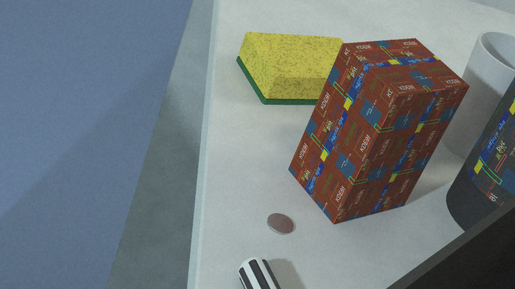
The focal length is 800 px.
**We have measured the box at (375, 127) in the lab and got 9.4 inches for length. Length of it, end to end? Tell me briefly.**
The overall length of the box at (375, 127) works out to 9.4 inches.

